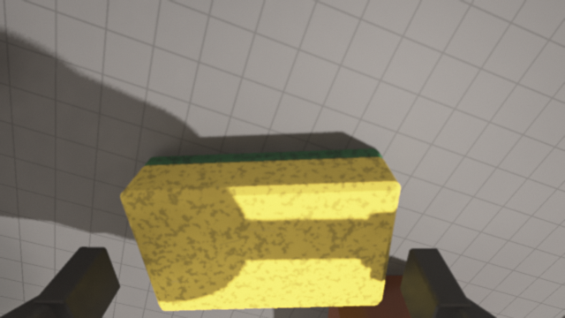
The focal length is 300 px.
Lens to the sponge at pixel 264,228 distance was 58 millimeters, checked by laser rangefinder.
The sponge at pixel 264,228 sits 58 millimeters from the camera.
